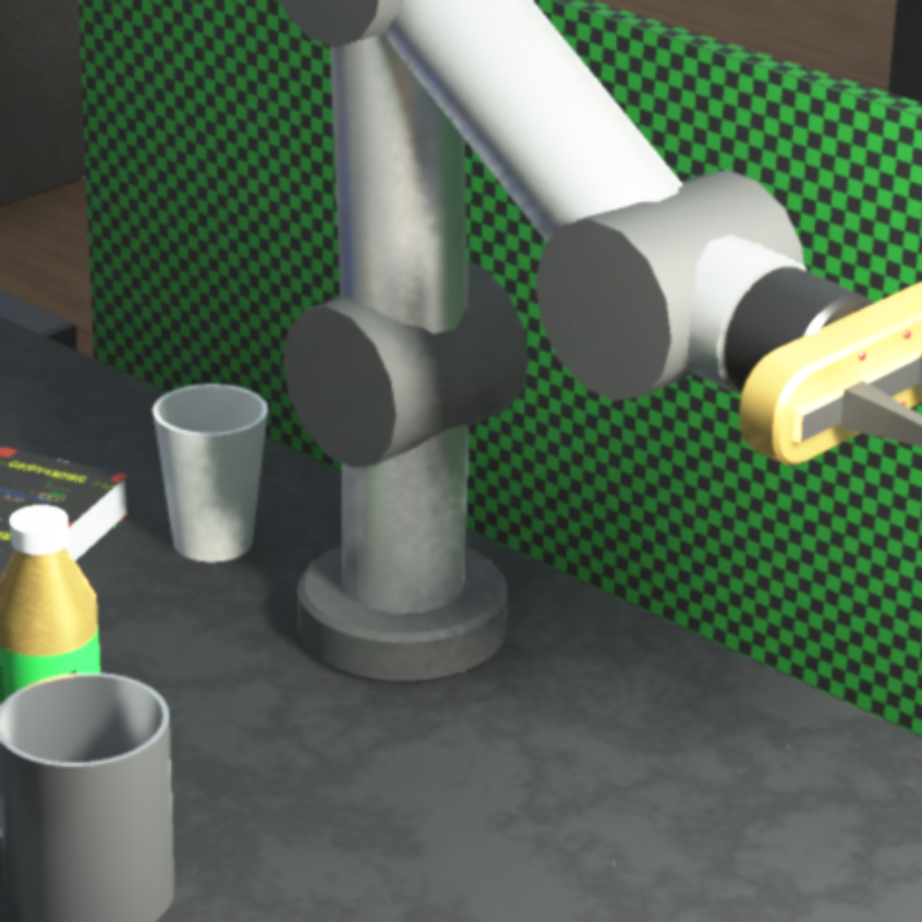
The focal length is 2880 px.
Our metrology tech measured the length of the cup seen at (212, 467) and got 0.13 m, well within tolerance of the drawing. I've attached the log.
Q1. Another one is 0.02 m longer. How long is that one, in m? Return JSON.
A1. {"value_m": 0.15}

